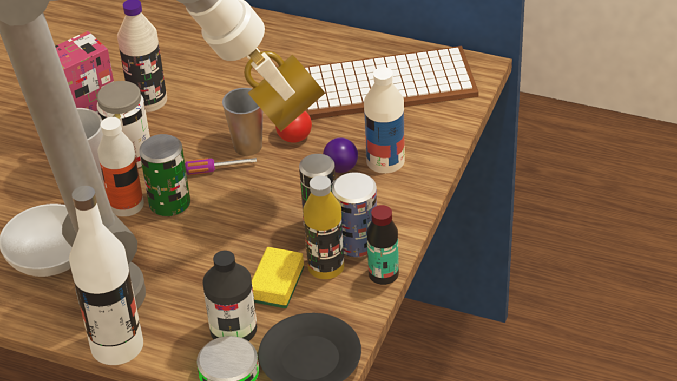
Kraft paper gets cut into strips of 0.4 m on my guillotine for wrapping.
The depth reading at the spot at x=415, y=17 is 2.6 m.
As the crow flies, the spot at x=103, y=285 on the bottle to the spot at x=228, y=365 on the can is 0.2 m.
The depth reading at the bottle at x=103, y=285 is 2 m.
